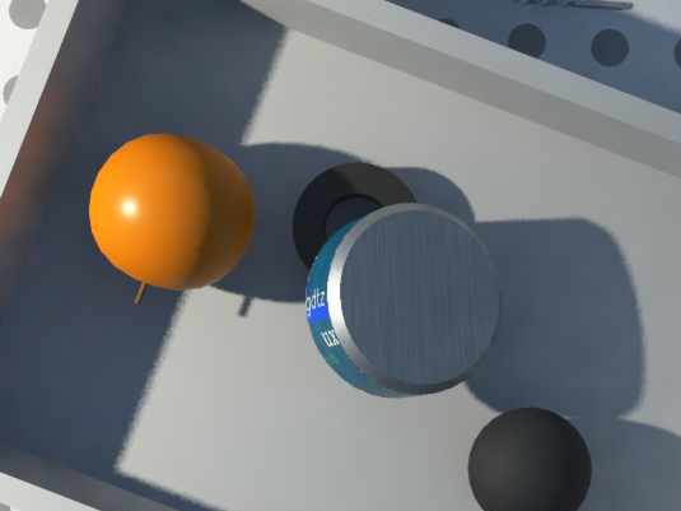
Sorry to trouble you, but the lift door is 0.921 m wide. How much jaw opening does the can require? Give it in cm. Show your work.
Distance from the camera: about 60.4 cm
Opposite edges: (317, 347), (492, 259)
Apparent span = sqrt((492 - 317)^2 + (347 - 259)^2) = 196 px
Focal length: about 1360 px
True span = distance from the camera * apparent span / focal length = 60.4 * 196 / 1360 = 8.7 cm
